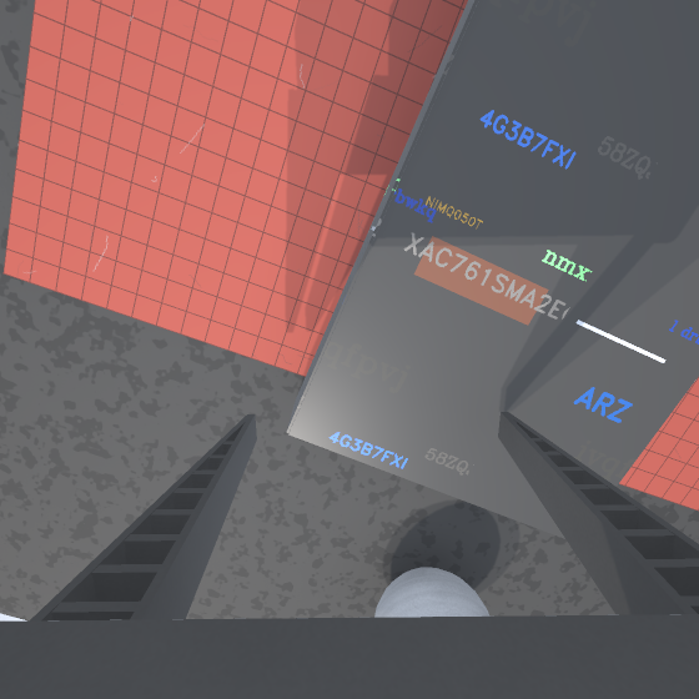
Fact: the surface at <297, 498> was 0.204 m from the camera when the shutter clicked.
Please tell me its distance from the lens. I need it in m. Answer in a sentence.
The surface at <297, 498> is at a depth of 0.204 m.
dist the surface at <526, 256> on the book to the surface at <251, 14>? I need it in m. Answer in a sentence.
A string stretched from the surface at <526, 256> on the book to the surface at <251, 14> would measure 0.126 m.
